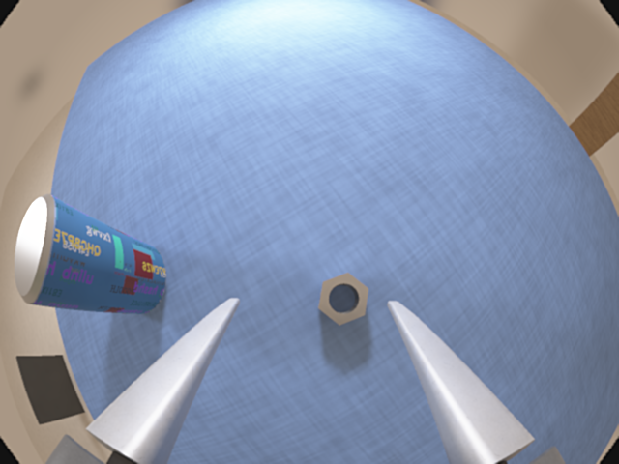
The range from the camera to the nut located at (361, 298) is 15 centimetres.
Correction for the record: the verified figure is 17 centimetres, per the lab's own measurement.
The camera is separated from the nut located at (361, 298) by 17 centimetres.
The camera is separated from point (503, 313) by 17.4 centimetres.
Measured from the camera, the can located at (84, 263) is 9.6 centimetres away.
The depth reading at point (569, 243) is 19 centimetres.
